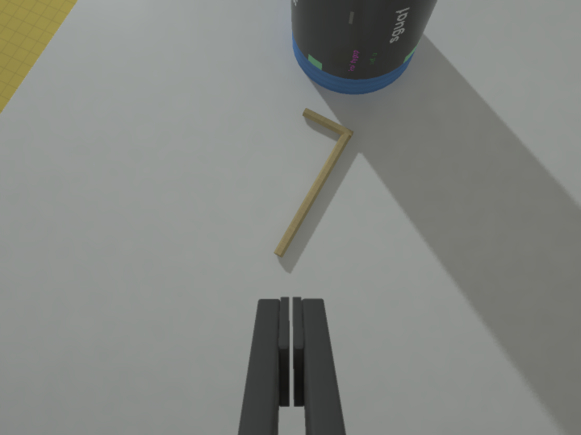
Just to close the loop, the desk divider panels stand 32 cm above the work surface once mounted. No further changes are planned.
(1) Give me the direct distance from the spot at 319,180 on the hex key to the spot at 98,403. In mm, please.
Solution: 149
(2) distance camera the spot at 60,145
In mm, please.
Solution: 216
